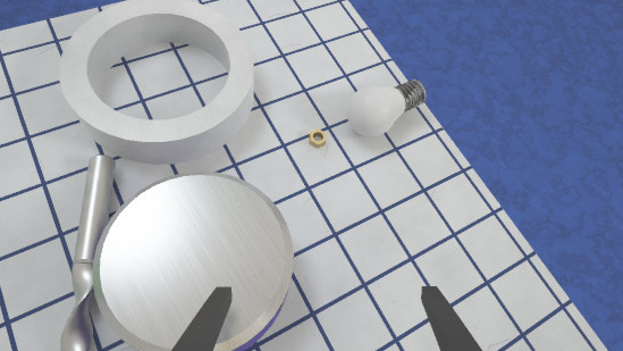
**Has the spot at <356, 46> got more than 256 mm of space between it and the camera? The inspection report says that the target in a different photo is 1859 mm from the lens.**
yes

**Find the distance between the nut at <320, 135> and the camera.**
The nut at <320, 135> is at a depth of 264 mm.

